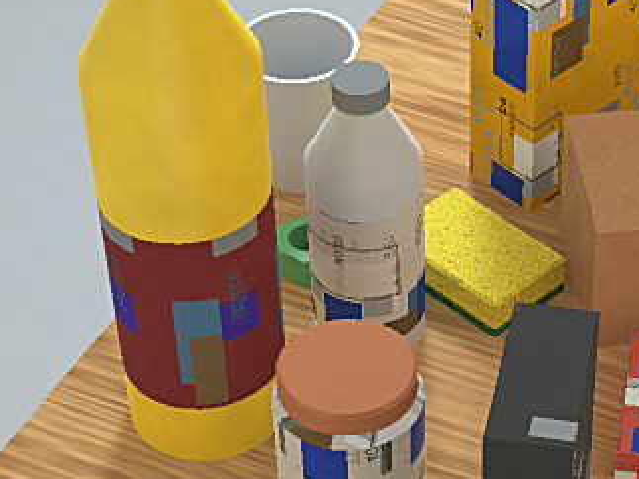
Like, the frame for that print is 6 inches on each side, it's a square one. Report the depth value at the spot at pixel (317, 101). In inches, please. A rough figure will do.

48

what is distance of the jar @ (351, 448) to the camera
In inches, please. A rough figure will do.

38

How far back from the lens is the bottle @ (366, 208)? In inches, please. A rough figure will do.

42

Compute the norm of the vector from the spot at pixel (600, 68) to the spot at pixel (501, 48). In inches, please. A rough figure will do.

3

